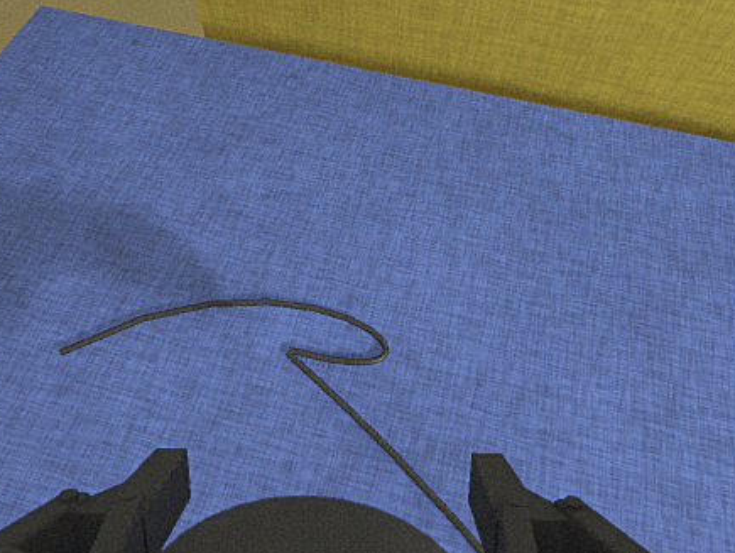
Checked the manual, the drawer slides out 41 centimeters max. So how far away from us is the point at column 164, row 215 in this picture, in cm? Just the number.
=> 30.7
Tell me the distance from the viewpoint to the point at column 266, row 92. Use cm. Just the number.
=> 36
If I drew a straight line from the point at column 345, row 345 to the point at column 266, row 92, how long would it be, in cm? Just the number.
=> 19.1
